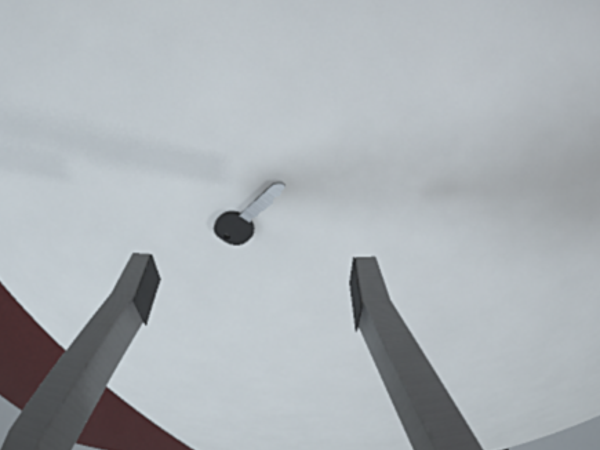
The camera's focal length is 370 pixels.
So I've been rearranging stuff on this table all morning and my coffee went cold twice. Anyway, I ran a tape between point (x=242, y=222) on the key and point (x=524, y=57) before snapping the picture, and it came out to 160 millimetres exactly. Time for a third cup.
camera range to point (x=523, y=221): 194 millimetres
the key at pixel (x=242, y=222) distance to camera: 193 millimetres
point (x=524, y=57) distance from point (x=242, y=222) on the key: 160 millimetres
